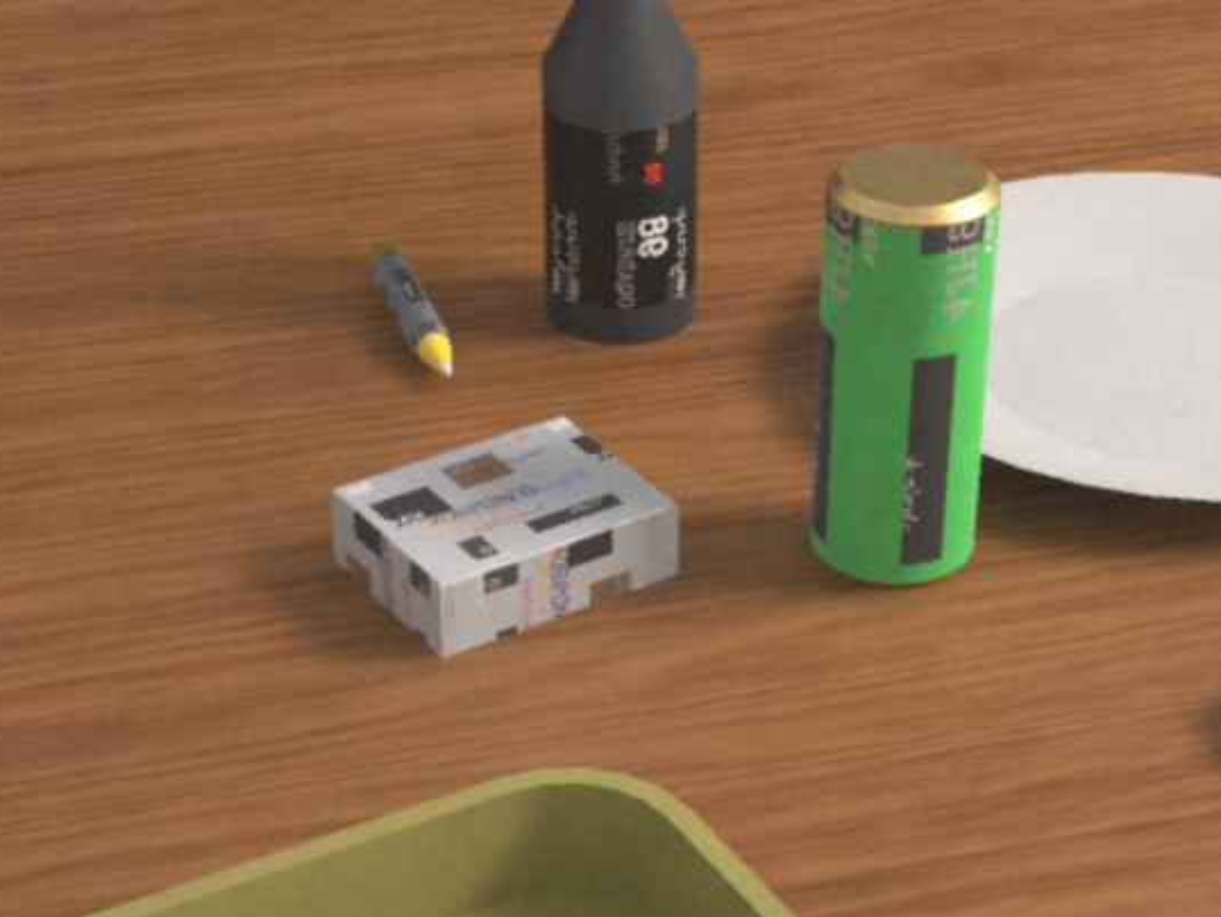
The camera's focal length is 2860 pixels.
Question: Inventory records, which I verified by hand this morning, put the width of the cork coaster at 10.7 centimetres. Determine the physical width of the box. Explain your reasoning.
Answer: Distance: about 91.1 cm
Endpoints: (360, 583), (650, 486)
Apparent size = sqrt((650 - 360)^2 + (583 - 486)^2) = 306 px
Actual size = distance * apparent size / focal length = 91.1 * 306 / 2860 = 9.7 cm
